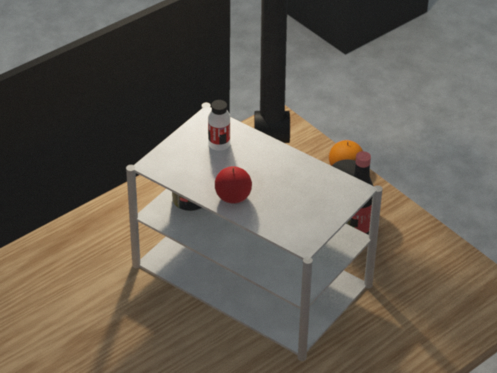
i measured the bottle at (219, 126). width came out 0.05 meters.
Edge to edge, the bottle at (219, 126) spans 0.05 meters.
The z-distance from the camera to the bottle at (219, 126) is 3.13 meters.
